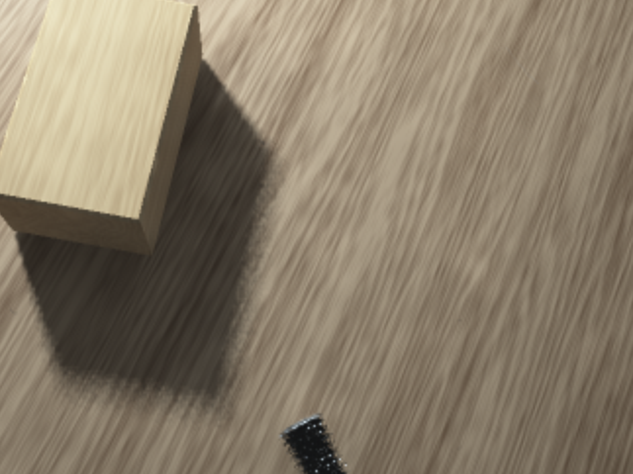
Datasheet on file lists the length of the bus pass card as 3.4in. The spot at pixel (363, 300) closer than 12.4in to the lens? No.
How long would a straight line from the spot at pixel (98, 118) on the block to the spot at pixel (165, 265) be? Roughly 2.7in in a straight line.
